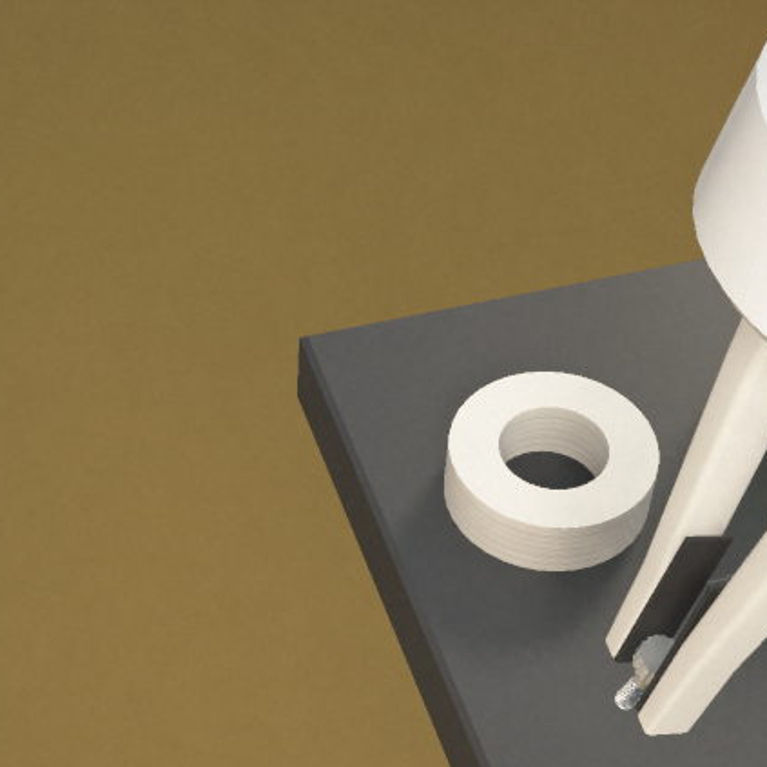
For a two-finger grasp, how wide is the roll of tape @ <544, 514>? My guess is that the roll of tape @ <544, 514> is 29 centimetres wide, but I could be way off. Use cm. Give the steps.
Depth ≈ 64.4 cm
Opposite edges: (448, 451), (651, 491)
Size in pixels = sqrt((651 - 448)^2 + (491 - 451)^2) = 207 px
Focal length ≈ 2260 px
Real size = depth * size in pixels / focal length = 64.4 * 207 / 2260 = 5.9 cm
